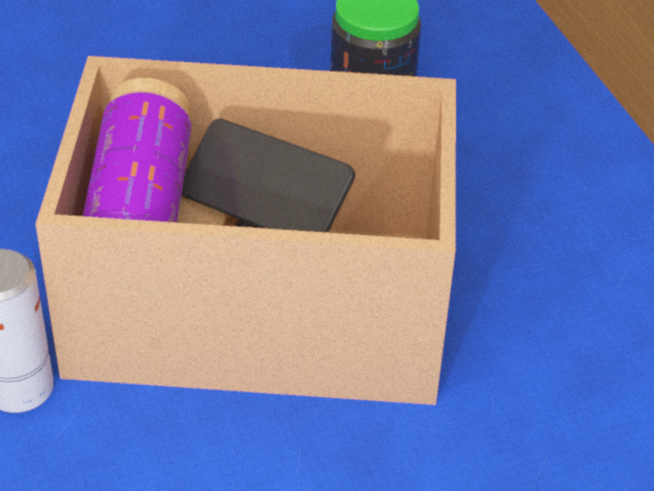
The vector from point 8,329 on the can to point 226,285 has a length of 16.2 centimeters.
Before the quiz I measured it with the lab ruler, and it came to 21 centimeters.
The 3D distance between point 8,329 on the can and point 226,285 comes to 21 centimeters.
